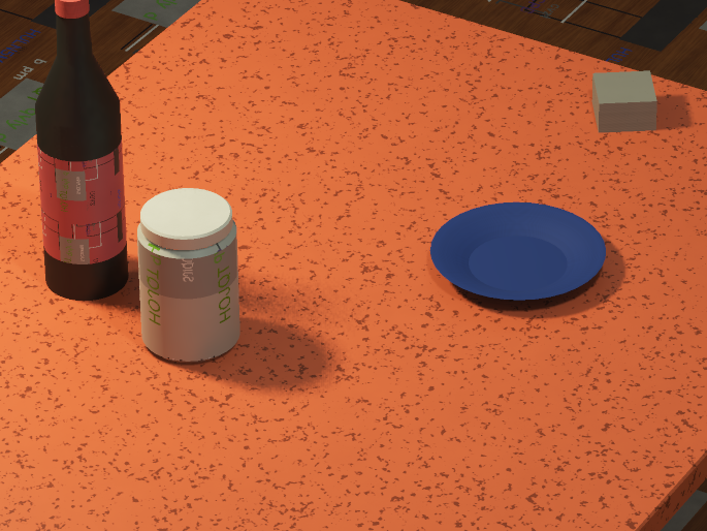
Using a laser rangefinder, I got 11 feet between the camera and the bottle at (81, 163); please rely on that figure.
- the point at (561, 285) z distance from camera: 11 feet
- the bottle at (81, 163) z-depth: 11 feet
